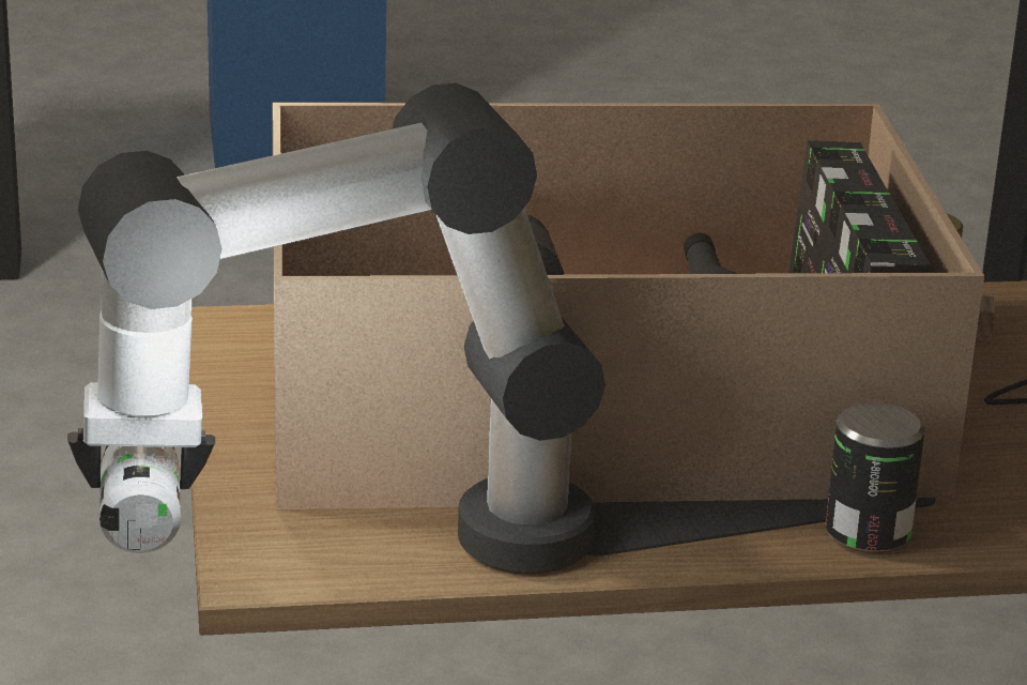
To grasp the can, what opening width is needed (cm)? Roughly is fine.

It measures about 7 cm.

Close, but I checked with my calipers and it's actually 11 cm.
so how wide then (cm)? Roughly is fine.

It's 11 cm.

